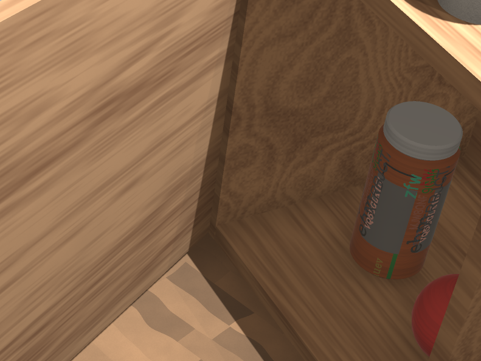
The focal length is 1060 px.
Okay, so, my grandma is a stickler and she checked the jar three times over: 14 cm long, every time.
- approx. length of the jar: 14 cm.
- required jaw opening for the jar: 6 cm.
